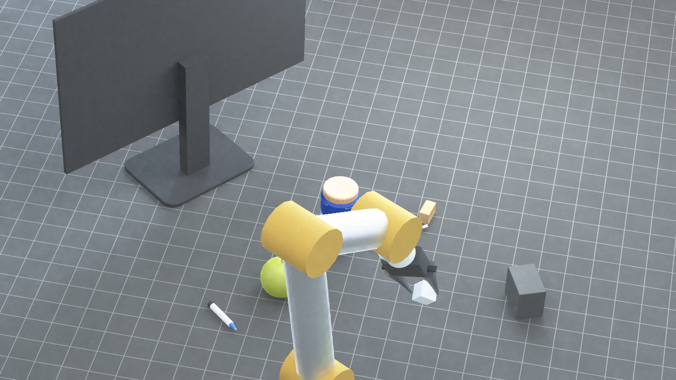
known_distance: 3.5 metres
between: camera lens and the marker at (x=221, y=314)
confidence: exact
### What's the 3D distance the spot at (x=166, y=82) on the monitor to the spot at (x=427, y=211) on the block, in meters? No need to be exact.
0.6

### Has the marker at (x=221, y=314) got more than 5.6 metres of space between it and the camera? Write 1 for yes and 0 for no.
0

